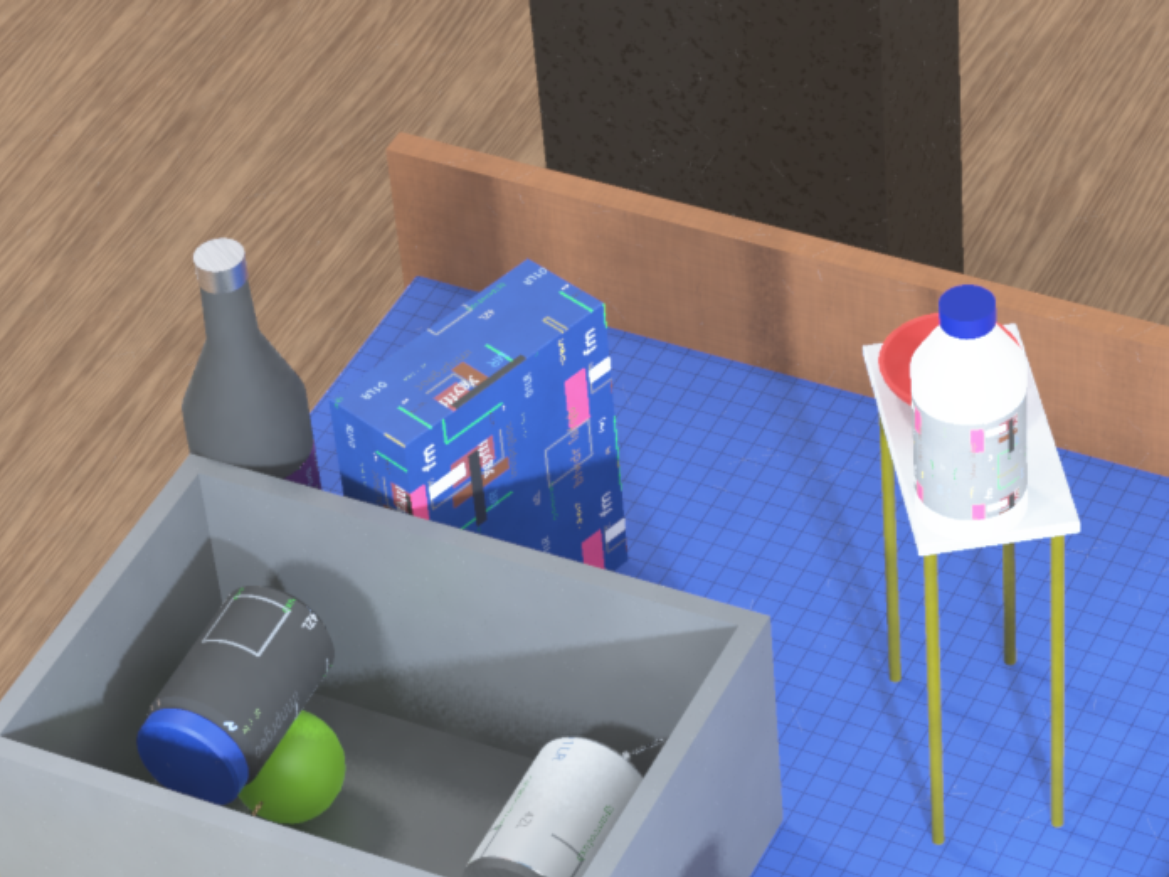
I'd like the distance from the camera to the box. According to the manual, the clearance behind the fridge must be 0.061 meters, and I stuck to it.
2.59 meters.

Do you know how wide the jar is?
0.07 meters.

